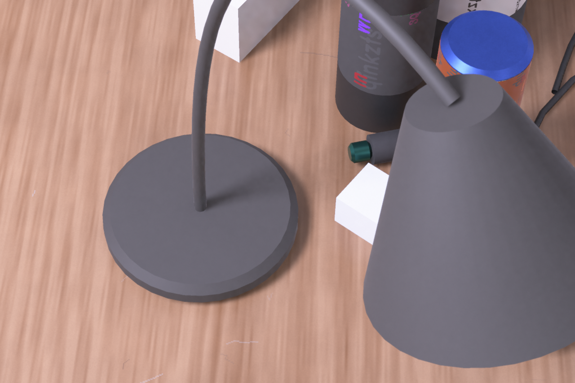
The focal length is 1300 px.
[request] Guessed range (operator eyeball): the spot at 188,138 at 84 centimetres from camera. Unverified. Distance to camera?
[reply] 83.8 centimetres
